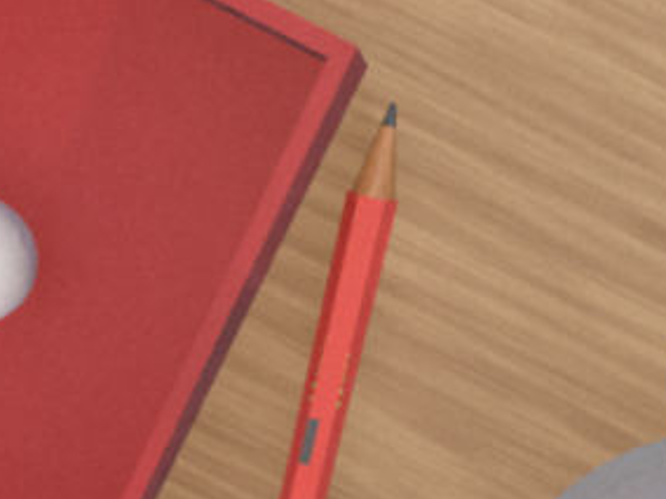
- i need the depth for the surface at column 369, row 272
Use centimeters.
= 13.9
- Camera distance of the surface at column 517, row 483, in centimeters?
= 15.2
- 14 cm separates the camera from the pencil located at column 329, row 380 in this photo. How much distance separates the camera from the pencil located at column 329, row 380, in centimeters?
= 14
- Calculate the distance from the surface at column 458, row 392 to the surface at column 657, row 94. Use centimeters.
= 6.3
